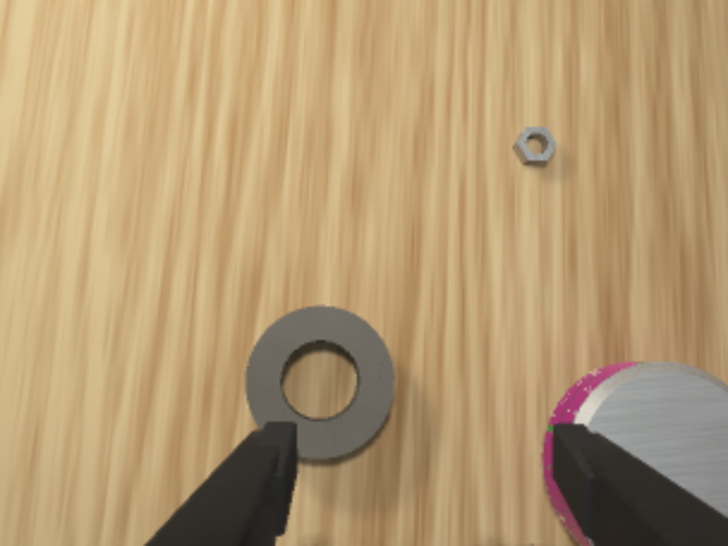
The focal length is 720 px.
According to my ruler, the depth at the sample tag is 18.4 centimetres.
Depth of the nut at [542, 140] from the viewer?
33 centimetres
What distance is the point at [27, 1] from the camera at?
32.2 centimetres
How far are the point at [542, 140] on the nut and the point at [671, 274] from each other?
8.5 centimetres
